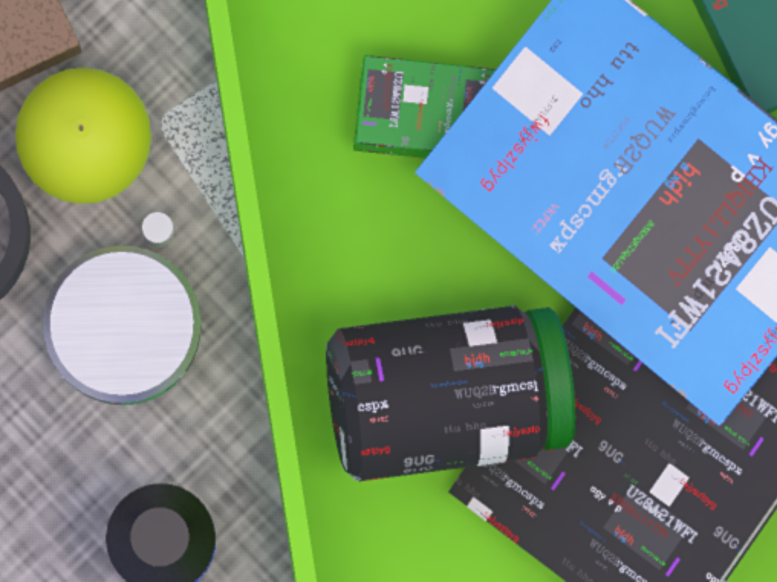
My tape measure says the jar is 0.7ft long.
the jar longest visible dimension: 0.7ft
